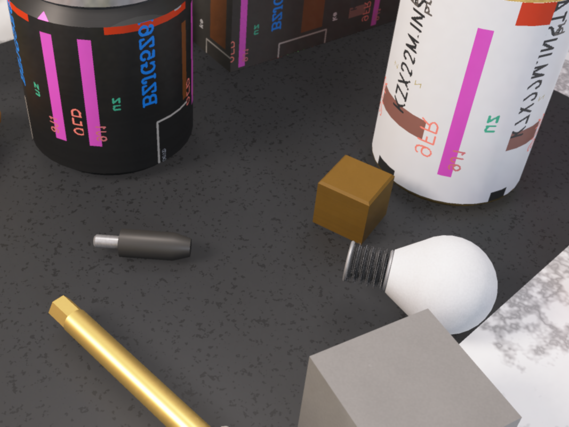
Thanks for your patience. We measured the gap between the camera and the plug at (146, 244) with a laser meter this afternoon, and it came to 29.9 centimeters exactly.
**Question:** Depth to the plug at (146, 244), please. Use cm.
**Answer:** The plug at (146, 244) has a depth from the camera of 29.9 centimeters.

